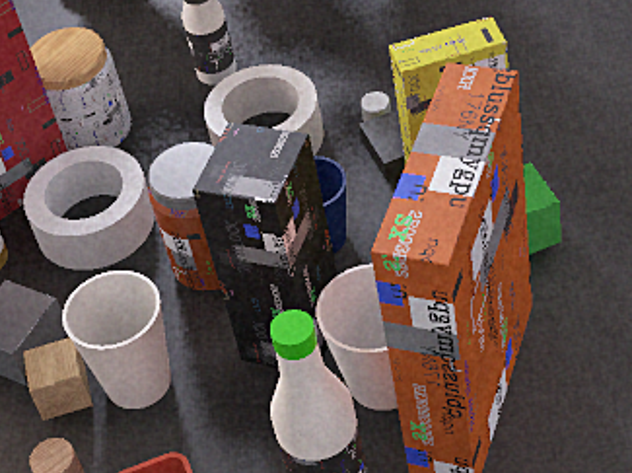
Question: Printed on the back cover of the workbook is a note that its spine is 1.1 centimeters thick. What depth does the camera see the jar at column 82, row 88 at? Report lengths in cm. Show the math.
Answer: True size ~ 12.0 cm
Endpoints: (62, 30), (104, 145)
Size in the image = sqrt((104 - 62)**2 + (145 - 30)**2) = 122 px
Focal length ~ 1490 px
Distance from the camera = focal length * true size / size in the image = 1490 * 12.0 / 122 = 146.6 cm
